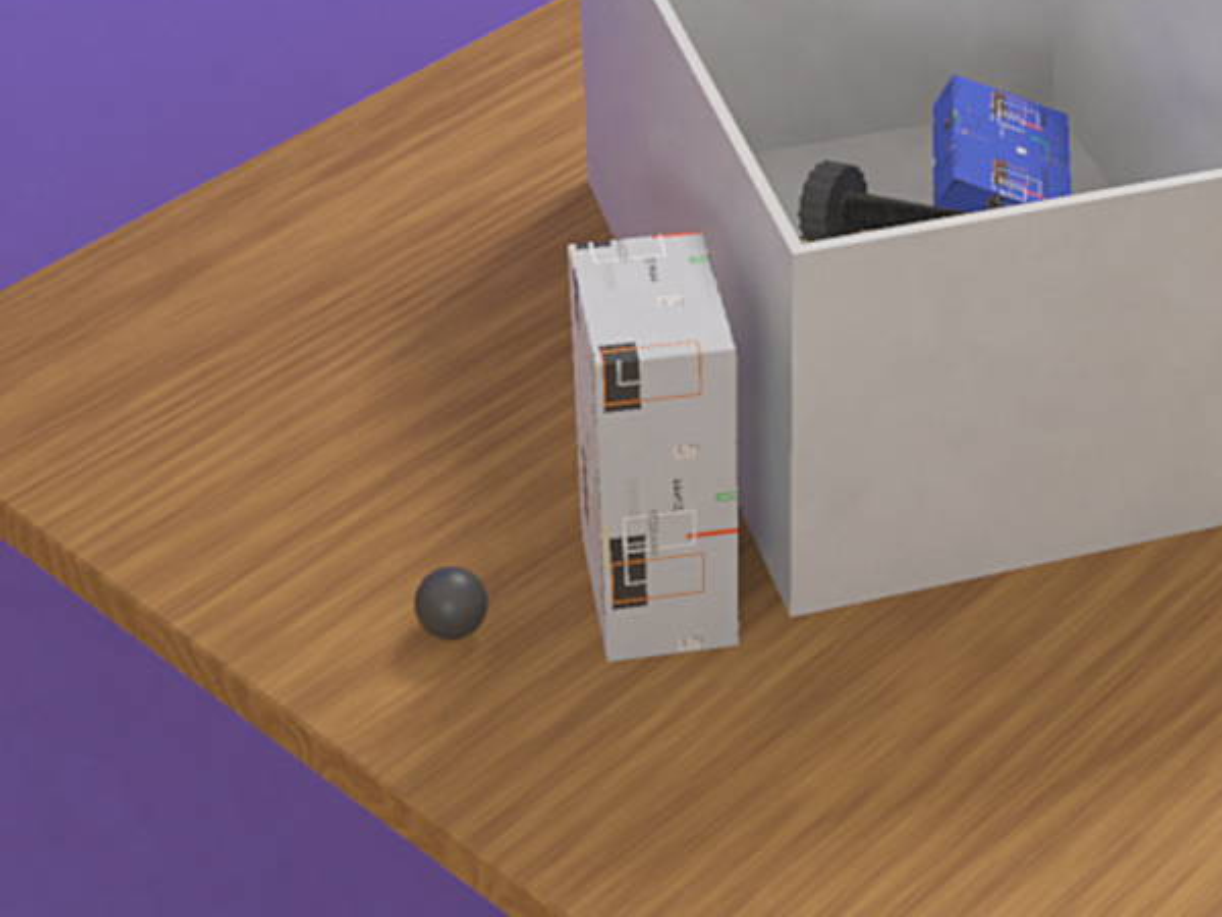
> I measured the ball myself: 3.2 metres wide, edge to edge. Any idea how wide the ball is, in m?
That 3.2 metres doesn't fit this picture. I'd estimate 0.04 metres.
